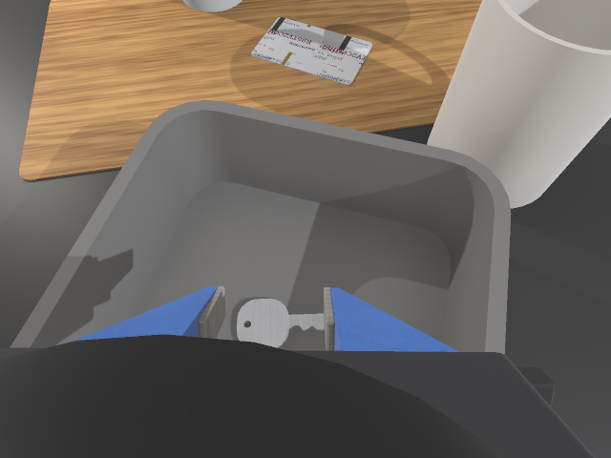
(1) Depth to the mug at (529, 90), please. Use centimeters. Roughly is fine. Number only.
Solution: 19
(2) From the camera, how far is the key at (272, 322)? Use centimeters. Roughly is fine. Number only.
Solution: 22
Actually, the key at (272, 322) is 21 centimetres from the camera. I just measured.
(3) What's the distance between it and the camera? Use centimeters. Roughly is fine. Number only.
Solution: 21
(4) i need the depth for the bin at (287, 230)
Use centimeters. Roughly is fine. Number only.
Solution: 24
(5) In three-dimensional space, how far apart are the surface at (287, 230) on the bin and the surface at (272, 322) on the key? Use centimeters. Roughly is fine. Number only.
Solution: 6
